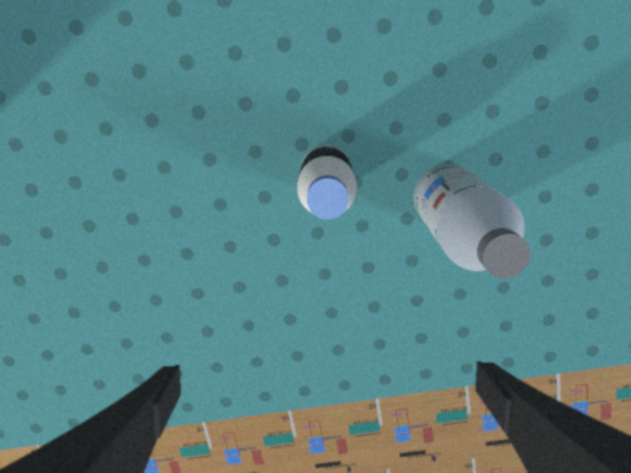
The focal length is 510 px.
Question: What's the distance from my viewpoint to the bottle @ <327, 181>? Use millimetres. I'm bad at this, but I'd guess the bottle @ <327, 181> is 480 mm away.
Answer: Roughly 361 mm.

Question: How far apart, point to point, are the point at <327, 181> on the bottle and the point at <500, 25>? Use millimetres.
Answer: I get 219 mm.

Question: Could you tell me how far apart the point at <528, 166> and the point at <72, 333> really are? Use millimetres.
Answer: Looks like 484 mm.

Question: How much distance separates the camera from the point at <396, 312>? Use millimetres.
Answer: Depth: 520 mm.

